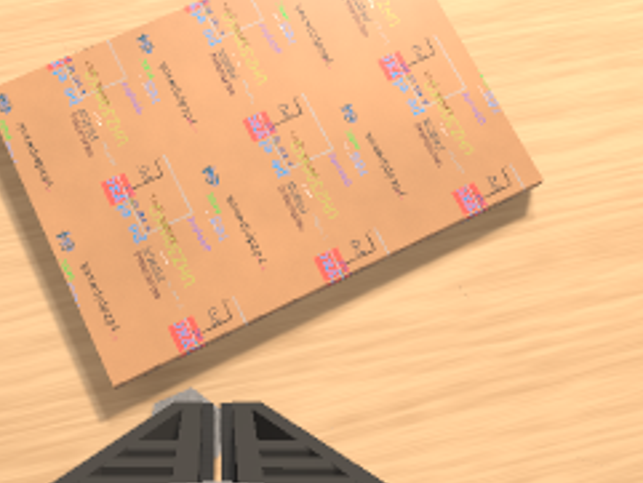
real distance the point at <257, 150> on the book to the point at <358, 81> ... 6.3 cm
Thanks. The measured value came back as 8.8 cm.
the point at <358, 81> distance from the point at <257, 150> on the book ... 8.8 cm
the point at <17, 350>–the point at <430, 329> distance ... 27.5 cm
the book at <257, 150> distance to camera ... 55.7 cm
